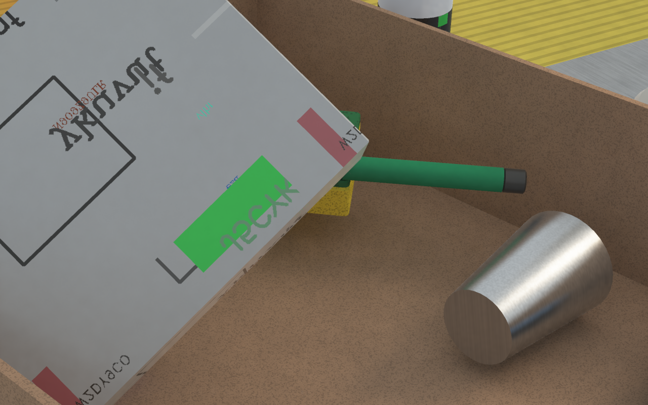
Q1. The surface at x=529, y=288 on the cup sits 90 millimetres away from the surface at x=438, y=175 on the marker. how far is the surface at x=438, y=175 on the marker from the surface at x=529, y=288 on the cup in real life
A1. 90 millimetres

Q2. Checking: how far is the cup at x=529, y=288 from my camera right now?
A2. 541 millimetres

